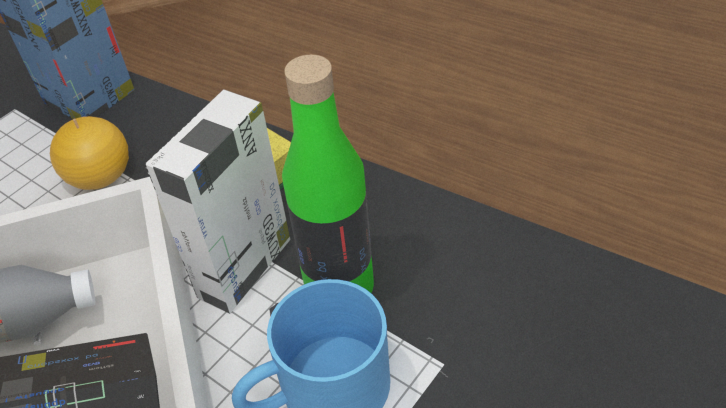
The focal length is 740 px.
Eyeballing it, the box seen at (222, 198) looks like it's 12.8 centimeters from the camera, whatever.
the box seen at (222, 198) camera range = 55.9 centimeters
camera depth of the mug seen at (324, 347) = 59.8 centimeters
